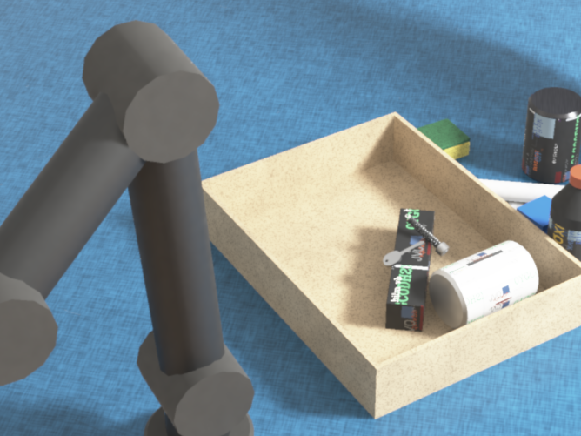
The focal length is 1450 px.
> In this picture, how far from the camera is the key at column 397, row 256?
About 1.73m
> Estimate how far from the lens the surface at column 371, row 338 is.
About 1.69m
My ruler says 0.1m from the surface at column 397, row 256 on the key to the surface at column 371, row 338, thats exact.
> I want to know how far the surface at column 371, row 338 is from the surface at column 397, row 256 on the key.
0.1m
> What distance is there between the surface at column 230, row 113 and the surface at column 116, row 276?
About 0.35m
